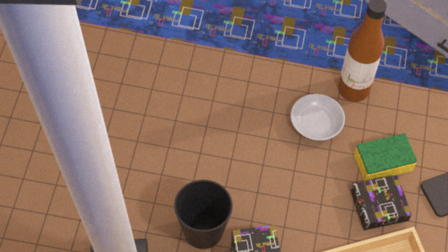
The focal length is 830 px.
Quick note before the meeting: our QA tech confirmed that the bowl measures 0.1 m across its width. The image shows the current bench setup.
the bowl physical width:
0.1 m
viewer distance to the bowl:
1.6 m
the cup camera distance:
1.4 m
